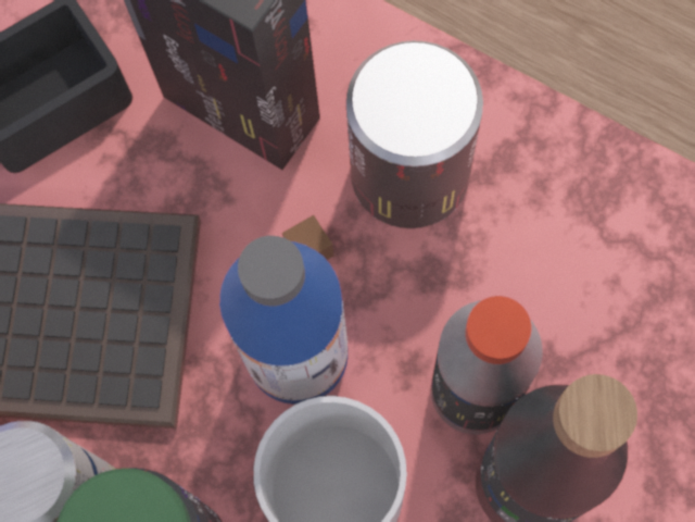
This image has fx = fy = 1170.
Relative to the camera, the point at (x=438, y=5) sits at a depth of 60 in.
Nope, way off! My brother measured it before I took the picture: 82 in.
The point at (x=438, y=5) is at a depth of 82 in.
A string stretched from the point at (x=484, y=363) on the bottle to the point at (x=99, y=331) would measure 13 in.
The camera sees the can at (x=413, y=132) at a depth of 33 in.
